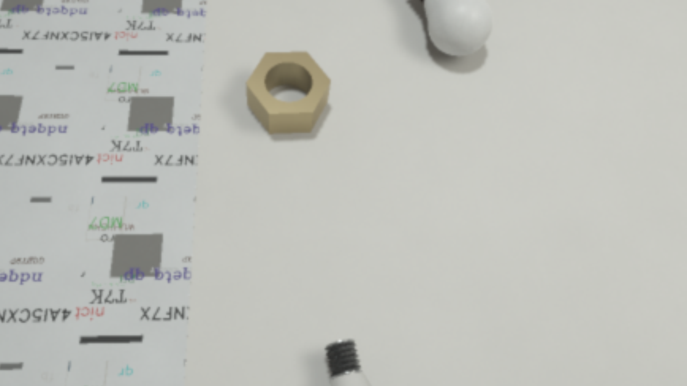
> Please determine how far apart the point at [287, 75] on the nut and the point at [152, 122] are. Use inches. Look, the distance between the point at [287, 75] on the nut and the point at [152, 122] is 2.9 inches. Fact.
2.9 inches
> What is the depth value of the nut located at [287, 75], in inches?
About 12.6 inches
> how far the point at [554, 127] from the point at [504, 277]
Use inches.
About 3.7 inches
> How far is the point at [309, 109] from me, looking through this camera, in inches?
About 11.7 inches
